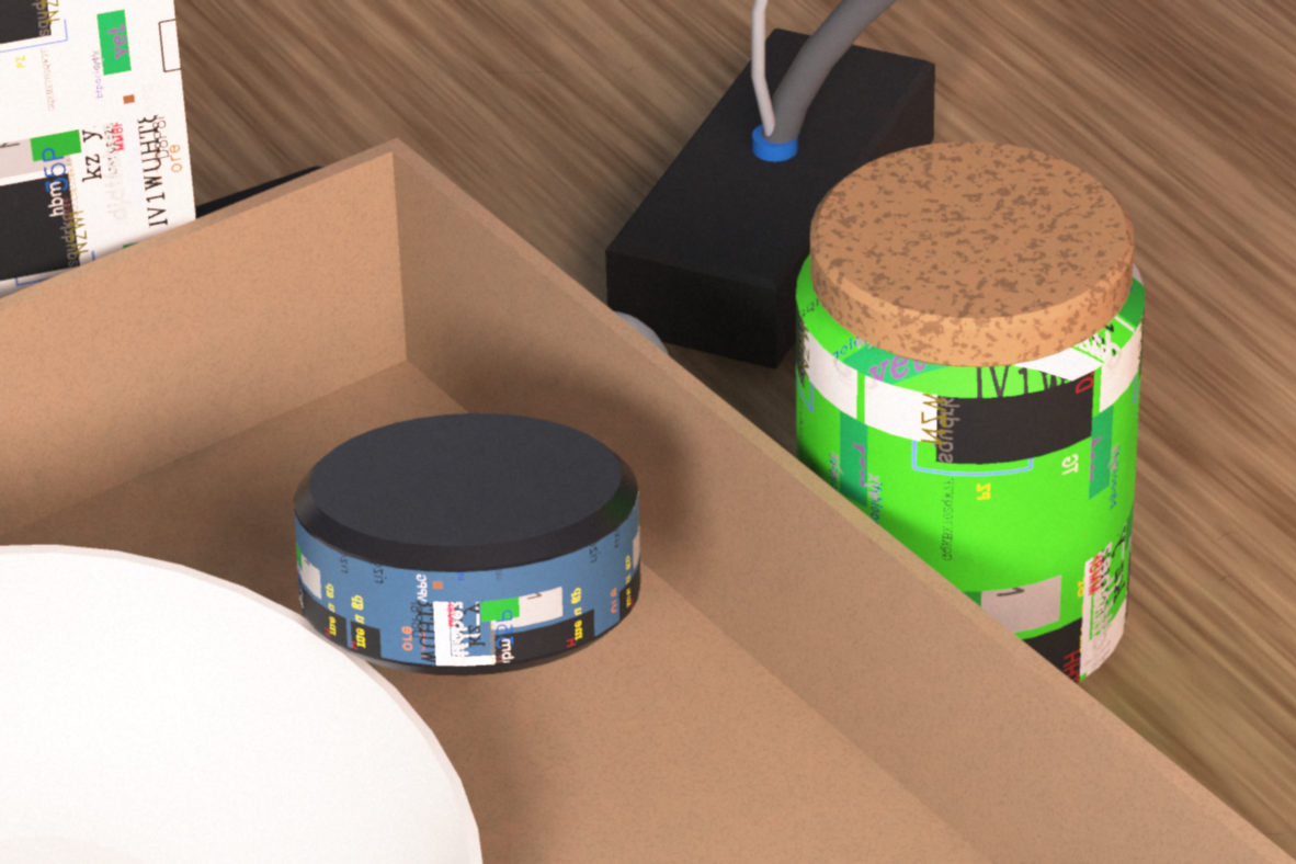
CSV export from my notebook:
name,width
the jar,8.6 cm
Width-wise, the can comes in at 8.4 cm.
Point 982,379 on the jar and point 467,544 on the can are 13.3 cm apart.
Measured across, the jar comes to 8.6 cm.
